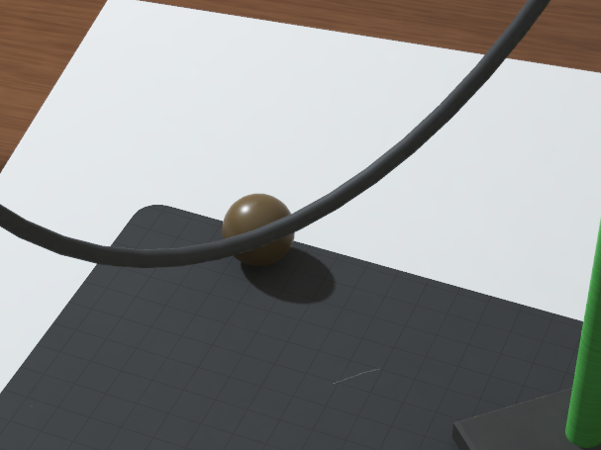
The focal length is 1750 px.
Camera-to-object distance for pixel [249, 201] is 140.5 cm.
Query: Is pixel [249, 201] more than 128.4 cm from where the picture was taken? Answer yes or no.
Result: yes
